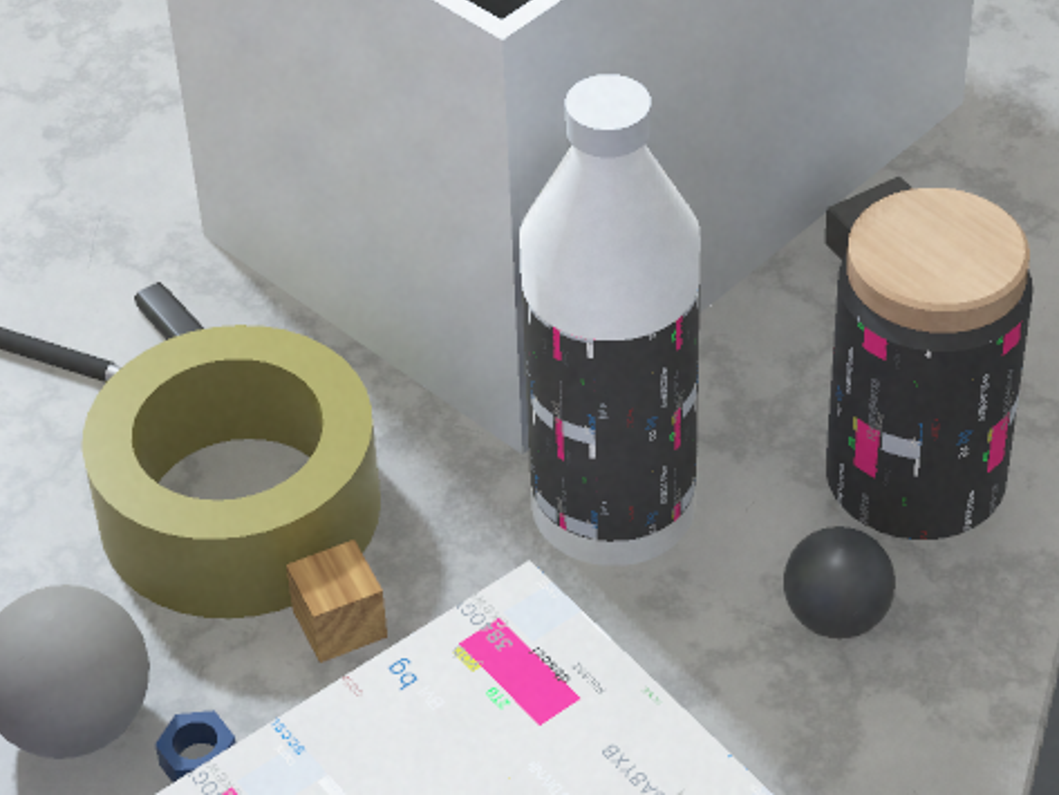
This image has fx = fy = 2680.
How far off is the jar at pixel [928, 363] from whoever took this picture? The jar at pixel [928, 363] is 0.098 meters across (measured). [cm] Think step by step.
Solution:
Real size ≈ 9.8 cm (your figure)
Edges: (834, 357), (1022, 370)
Size in the image = √((1022 − 834)² + (370 − 357)²) = 188 px
Depth = focal length × real size ÷ size in the image = 2680 × 9.8 ÷ 188 = 139.7 cm
